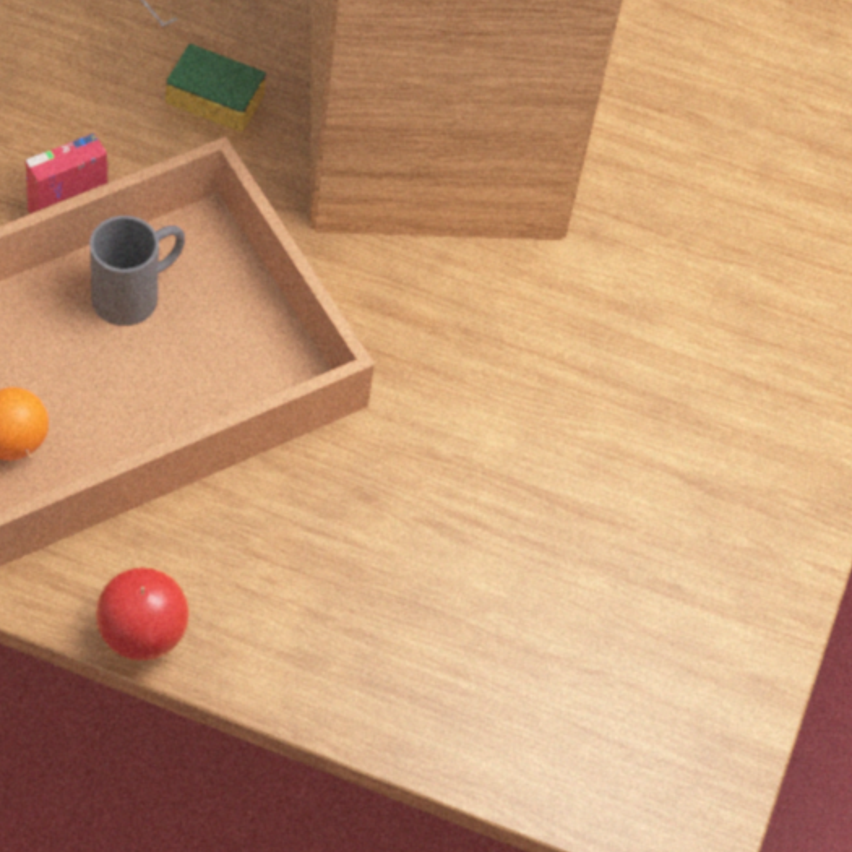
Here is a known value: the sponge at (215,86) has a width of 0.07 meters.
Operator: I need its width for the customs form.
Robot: 0.07 meters
